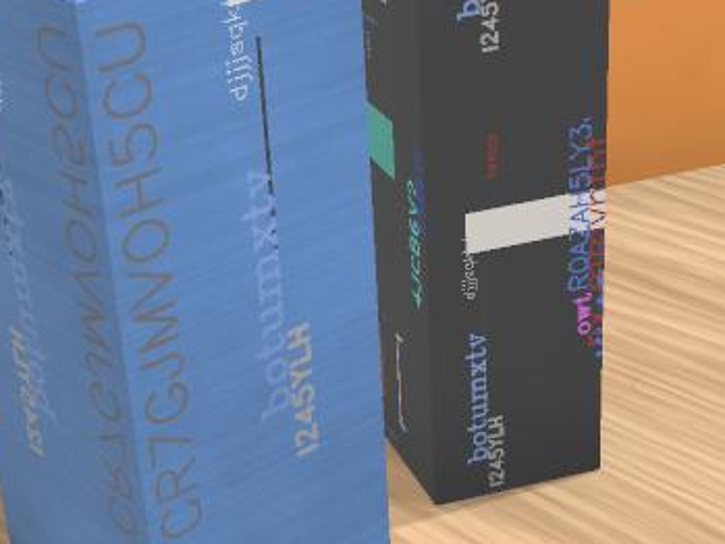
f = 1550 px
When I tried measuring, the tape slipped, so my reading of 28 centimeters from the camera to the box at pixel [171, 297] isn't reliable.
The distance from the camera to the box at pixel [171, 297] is 32.6 centimeters.
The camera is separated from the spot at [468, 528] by 46.8 centimeters.
